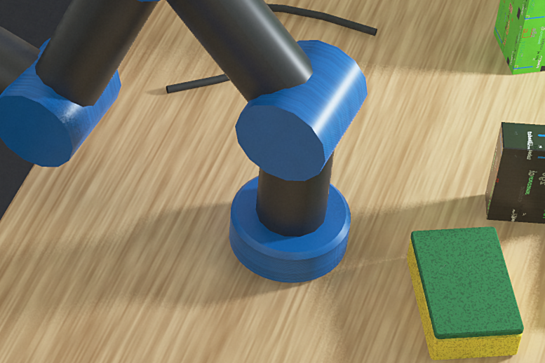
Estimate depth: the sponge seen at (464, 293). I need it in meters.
The camera is 1.31 m from the sponge seen at (464, 293).
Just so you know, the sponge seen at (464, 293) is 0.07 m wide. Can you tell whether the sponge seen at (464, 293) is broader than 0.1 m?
no
